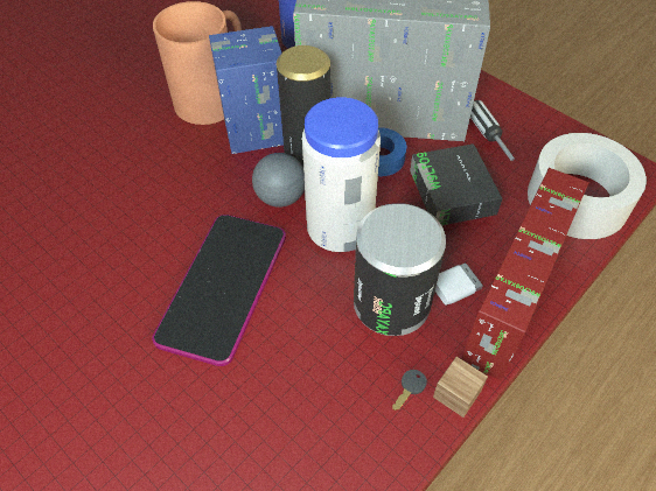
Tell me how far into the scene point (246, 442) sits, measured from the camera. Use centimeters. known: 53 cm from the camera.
53 cm.
